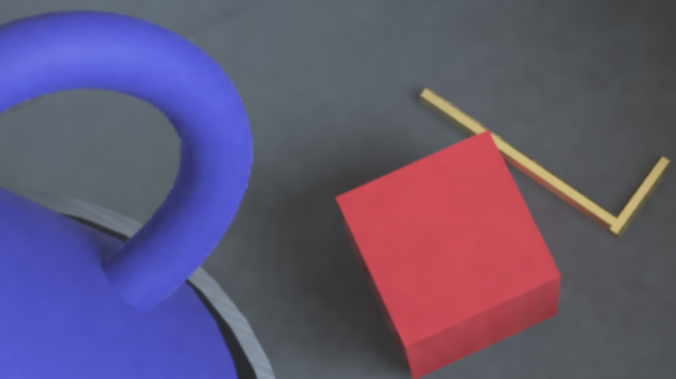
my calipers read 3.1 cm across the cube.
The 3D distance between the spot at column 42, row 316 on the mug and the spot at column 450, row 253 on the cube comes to 10.3 cm.
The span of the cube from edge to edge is 3.1 cm.
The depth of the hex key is 37.7 cm.
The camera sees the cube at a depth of 34.5 cm.
